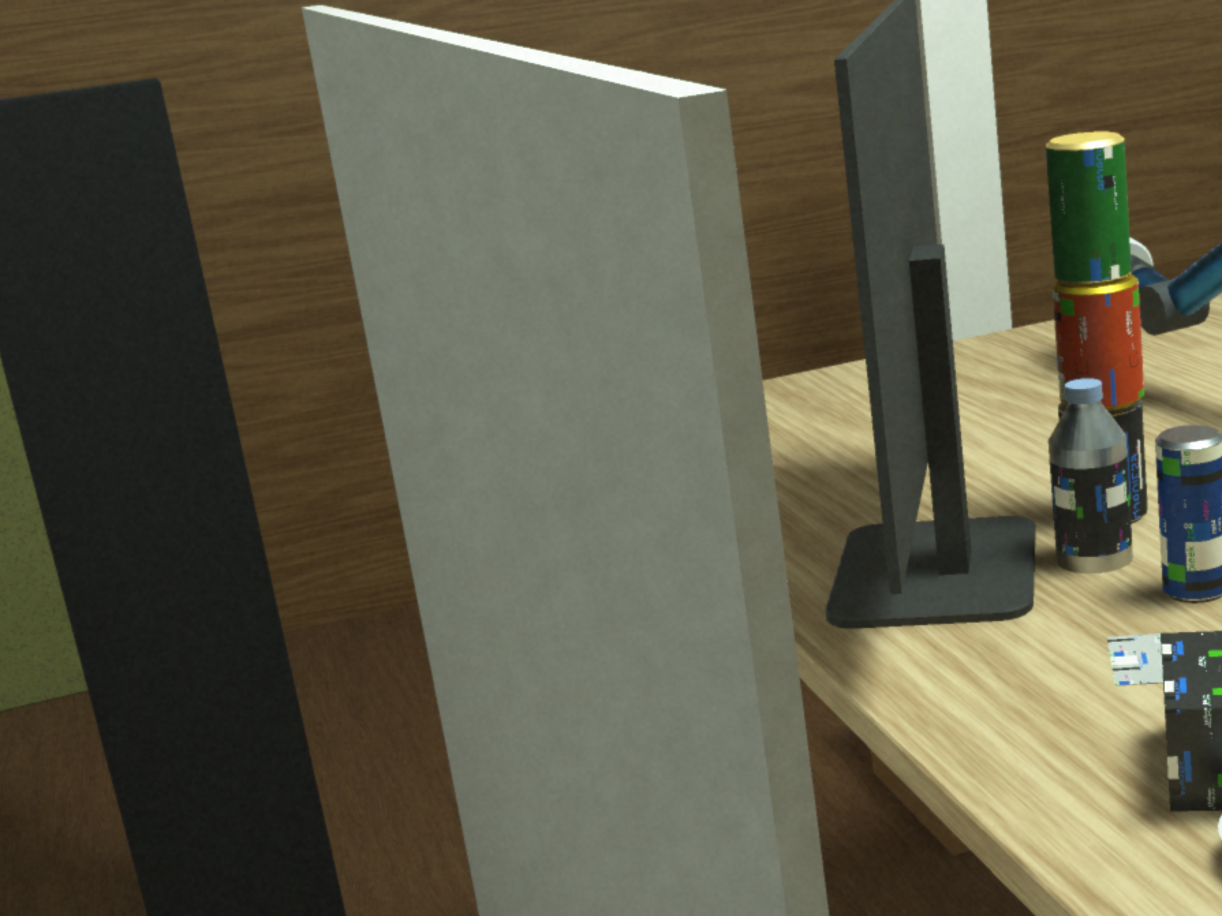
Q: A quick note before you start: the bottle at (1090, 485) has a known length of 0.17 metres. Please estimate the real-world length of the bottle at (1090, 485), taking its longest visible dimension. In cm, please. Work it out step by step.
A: True size = 17.0 cm (from the question)
There's nothing to calculate: the length is 17.0 cm.
